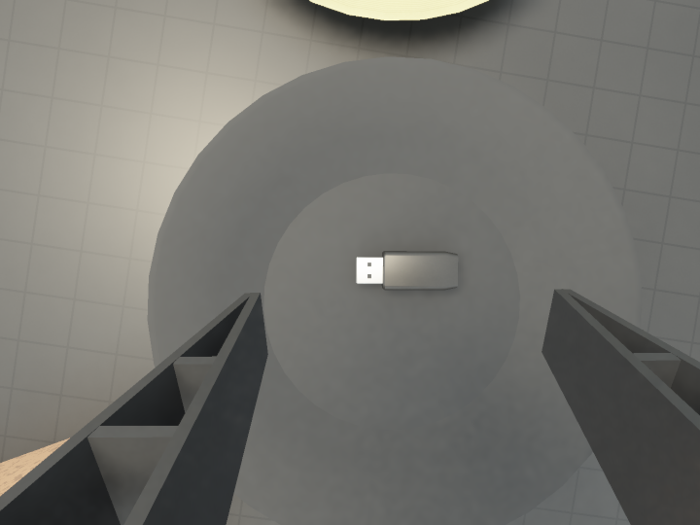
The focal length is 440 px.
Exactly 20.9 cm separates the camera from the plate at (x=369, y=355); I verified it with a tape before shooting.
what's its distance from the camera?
The depth is 20.9 cm.
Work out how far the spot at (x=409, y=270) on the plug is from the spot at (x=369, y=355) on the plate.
It comes to 4.5 cm.
